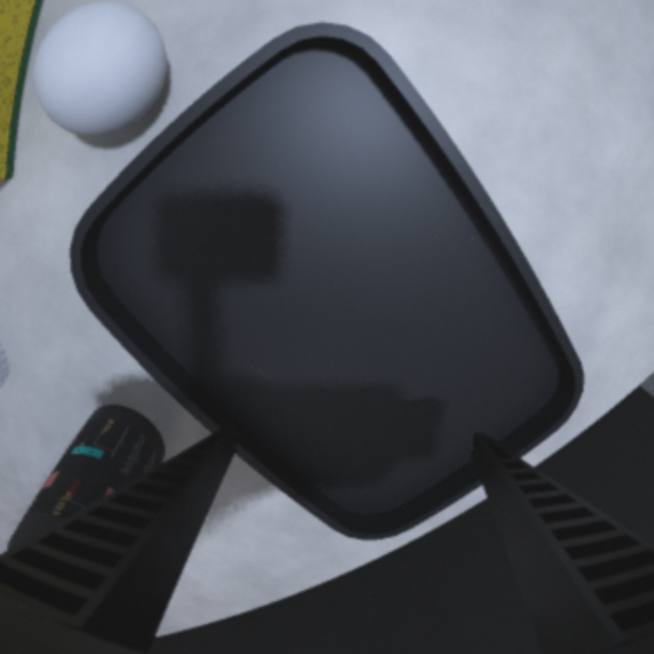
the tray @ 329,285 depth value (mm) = 198
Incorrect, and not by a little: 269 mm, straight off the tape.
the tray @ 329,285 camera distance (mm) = 269
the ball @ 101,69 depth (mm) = 152
